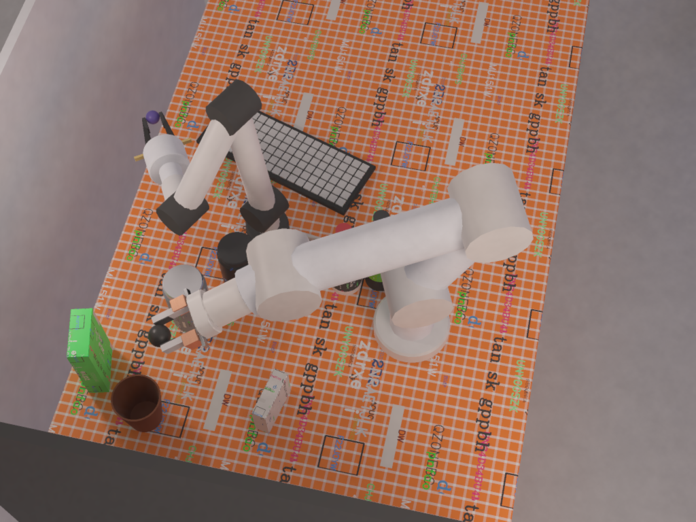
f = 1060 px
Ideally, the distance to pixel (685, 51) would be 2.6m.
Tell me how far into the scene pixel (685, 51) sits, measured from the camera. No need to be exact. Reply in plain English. Roughly 3.3m.
